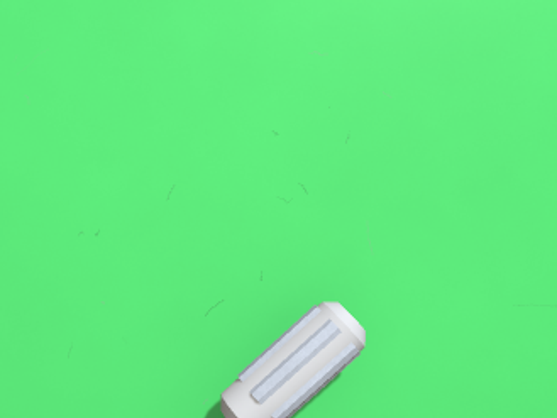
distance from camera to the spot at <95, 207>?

That's 0.22m.

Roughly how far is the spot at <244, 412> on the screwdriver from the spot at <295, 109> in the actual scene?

I get 0.085m.

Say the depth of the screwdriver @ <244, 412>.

Around 0.208m.

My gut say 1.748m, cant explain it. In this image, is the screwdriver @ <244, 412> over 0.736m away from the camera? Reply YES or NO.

NO

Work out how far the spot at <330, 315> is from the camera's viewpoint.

Estimated at 0.212m.

